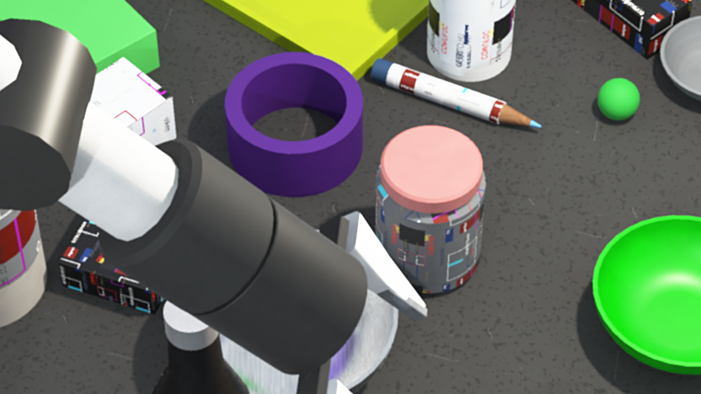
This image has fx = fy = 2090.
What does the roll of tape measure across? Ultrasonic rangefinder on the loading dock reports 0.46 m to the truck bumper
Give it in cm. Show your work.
Distance ~ 149.4 cm
Opposite edges: (227, 125), (362, 125)
Size in the image = 362 - 227 = 135 px
True size = distance * size in the image / focal length = 149.4 * 135 / 2090 = 9.7 cm
